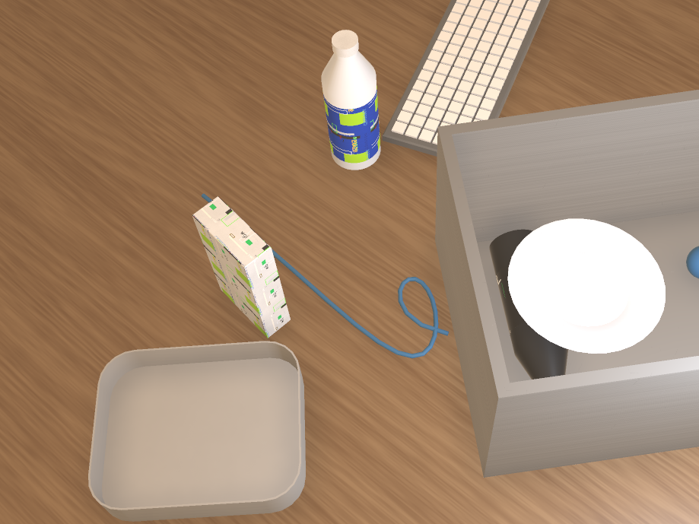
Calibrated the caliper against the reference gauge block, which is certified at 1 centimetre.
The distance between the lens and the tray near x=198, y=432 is 101.7 centimetres.
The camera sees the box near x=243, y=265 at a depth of 93.5 centimetres.
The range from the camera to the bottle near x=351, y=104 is 108 centimetres.
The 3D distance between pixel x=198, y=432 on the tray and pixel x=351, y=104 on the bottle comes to 41.5 centimetres.
